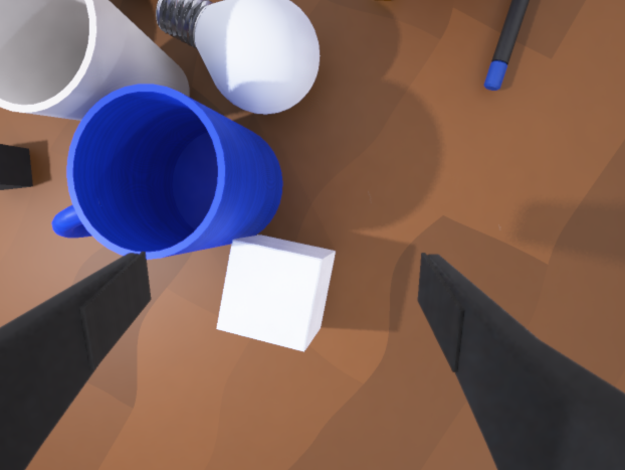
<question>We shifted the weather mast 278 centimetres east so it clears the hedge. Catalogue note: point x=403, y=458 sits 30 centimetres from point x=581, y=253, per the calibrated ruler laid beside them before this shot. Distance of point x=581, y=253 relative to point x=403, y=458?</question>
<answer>30 centimetres</answer>
